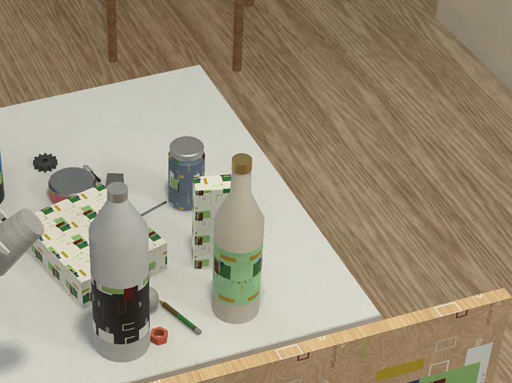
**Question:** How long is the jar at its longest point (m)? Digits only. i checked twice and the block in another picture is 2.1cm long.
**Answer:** 0.13

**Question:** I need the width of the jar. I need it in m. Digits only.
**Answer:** 0.06

